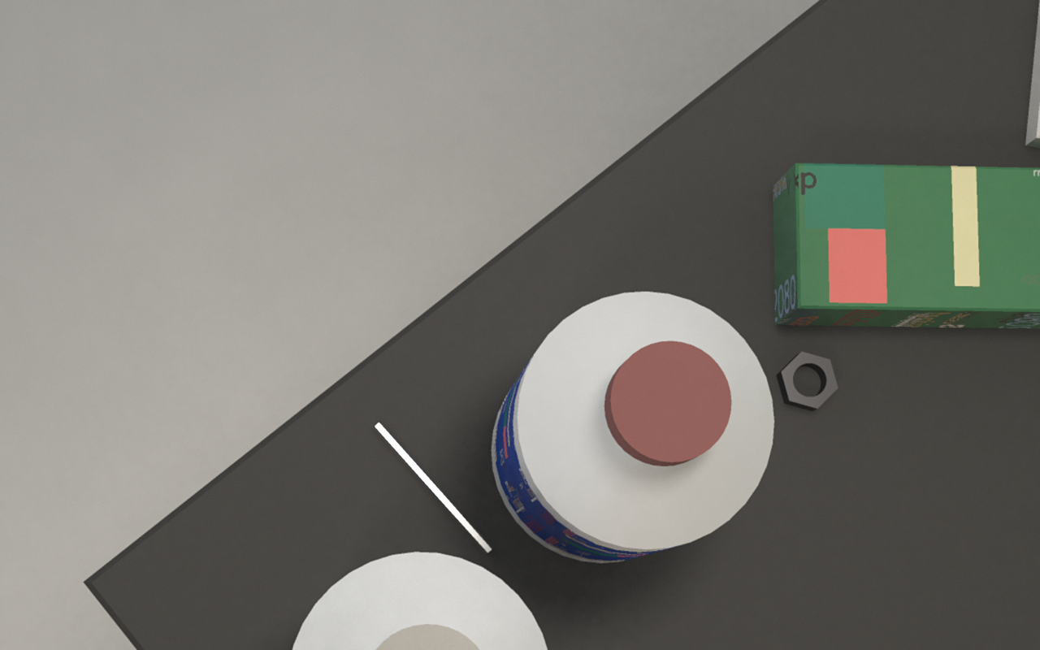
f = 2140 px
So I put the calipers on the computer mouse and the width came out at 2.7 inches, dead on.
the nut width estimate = 0.8 inches
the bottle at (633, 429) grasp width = 2.7 inches
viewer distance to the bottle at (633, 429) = 20.6 inches
